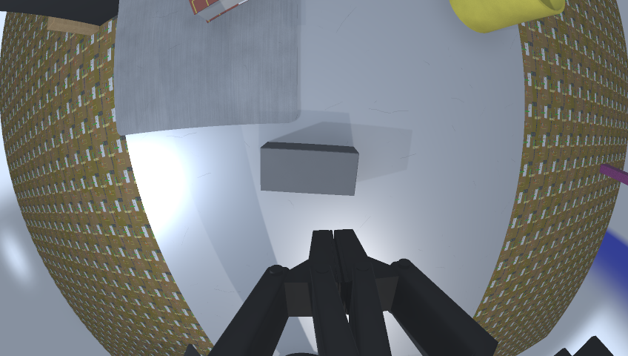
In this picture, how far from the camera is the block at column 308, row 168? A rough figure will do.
0.21 metres

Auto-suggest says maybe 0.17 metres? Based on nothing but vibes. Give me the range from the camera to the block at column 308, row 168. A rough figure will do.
0.21 metres

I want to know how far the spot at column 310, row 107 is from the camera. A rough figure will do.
0.22 metres

